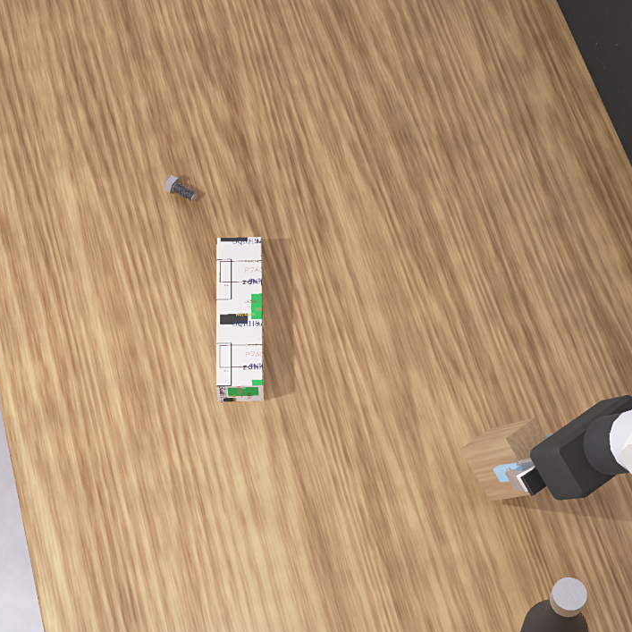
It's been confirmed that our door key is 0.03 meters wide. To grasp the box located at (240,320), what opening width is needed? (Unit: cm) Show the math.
Distance ≈ 172.9 cm
Edge pixels: (216, 319), (262, 319)
Size in the image = 262 - 216 = 46 px
Focal length ≈ 1580 px
True size = distance * size in the image / focal length = 172.9 * 46 / 1580 = 5.0 cm
